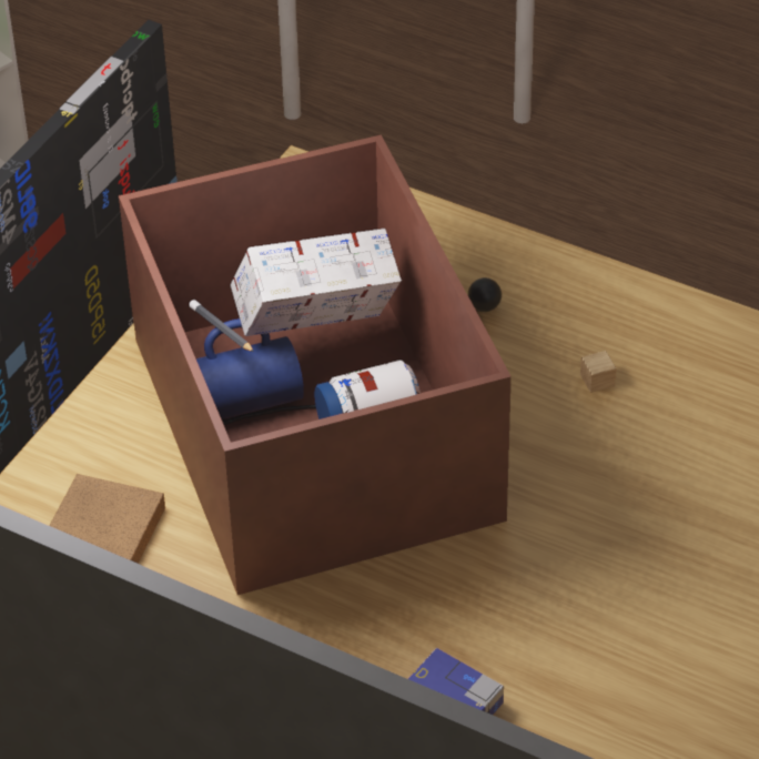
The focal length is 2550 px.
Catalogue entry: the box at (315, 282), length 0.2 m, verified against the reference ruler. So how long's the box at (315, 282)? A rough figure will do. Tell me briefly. Using the given value, 0.2 m.
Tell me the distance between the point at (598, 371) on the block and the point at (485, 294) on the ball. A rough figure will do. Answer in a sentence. It comes to 0.2 m.
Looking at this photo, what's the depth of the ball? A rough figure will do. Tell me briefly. Depth: 3.3 m.
